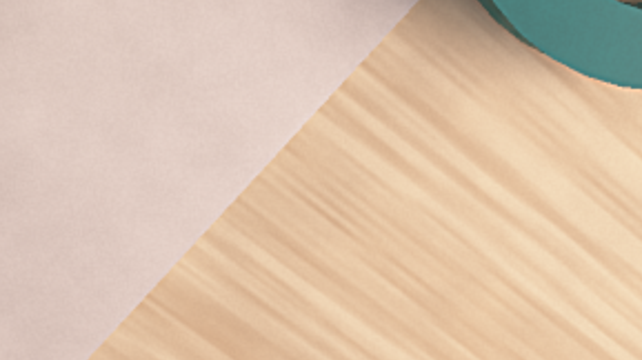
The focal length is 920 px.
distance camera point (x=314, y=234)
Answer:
26.8 centimeters
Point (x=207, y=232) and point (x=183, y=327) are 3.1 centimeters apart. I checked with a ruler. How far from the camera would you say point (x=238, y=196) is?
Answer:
25.7 centimeters
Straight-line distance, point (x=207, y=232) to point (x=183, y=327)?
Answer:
3.1 centimeters
